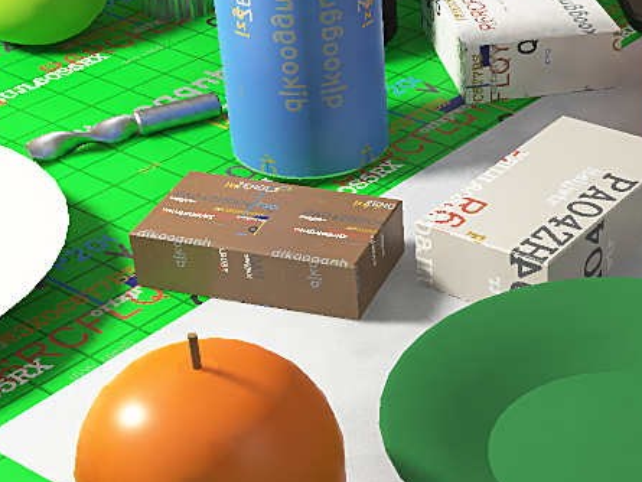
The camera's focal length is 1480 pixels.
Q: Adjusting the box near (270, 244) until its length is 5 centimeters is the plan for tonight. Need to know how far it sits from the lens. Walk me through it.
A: Physical span ≈ 9.4 cm
Edge pixels: (137, 226), (396, 262)
Span in pixels = √((396 − 137)² + (262 − 226)²) = 261 px
Distance from the camera = focal length × physical span ÷ span in pixels = 1480 × 9.4 ÷ 261 = 53.3 cm
